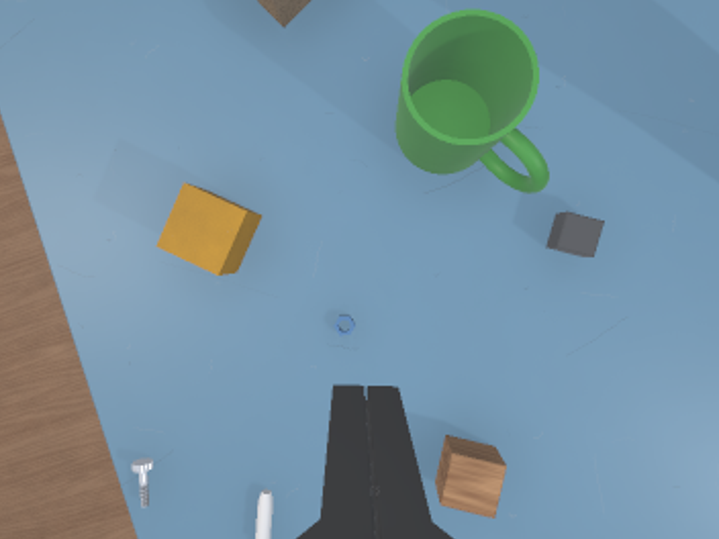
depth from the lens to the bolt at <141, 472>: 0.369 m
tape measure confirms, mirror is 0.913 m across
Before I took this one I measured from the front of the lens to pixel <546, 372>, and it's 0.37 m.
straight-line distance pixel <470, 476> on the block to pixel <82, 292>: 0.301 m
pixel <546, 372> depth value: 0.37 m
